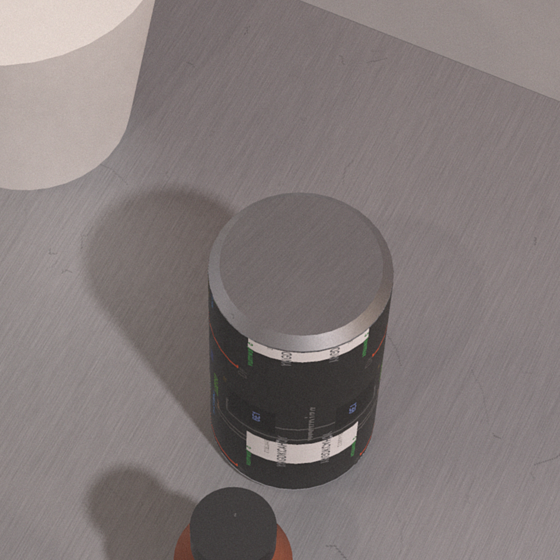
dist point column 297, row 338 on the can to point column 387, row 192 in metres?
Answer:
0.191 m.
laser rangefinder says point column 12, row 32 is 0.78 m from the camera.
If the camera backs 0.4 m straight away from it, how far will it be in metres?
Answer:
1.18 m.
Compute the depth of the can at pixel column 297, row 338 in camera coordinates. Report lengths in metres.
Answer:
0.707 m.
